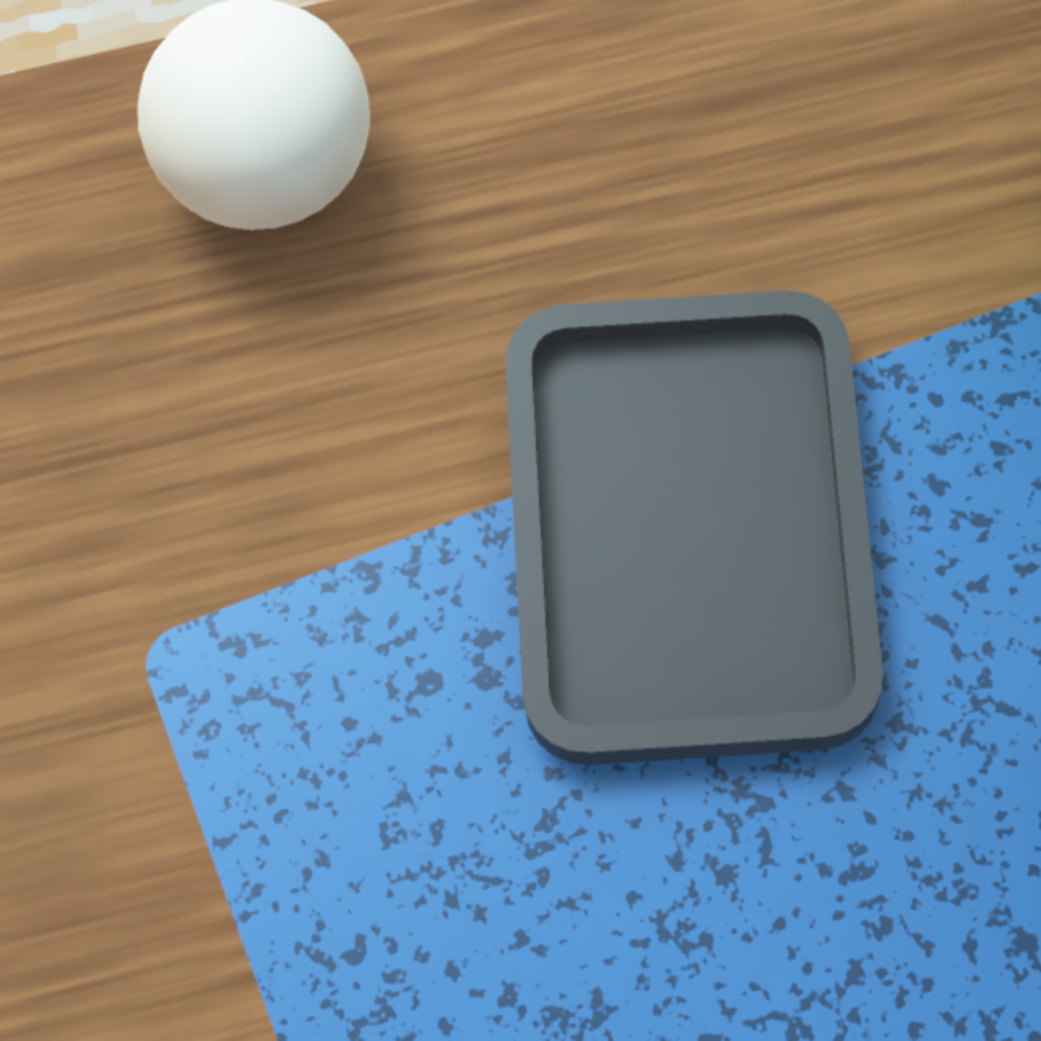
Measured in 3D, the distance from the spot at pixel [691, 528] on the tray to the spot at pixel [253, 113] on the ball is 14.4 centimetres.
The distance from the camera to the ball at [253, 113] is 67.7 centimetres.
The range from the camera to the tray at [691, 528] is 69 centimetres.
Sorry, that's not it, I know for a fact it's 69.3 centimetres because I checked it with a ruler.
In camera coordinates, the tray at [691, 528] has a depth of 69.3 centimetres.
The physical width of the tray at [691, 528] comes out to 8.4 centimetres.
